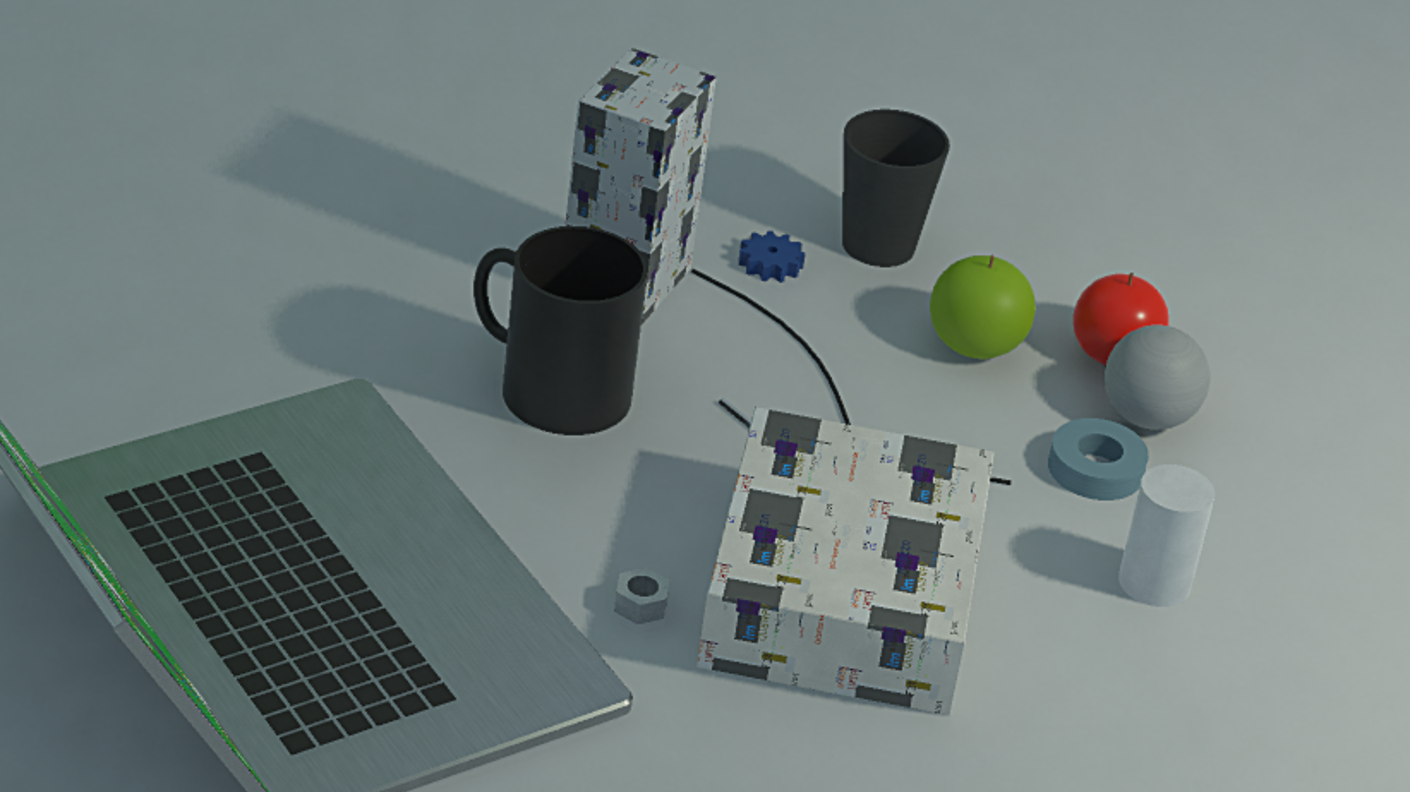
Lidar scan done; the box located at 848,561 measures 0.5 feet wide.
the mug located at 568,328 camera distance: 7 feet
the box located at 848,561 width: 0.5 feet
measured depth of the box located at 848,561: 6.7 feet
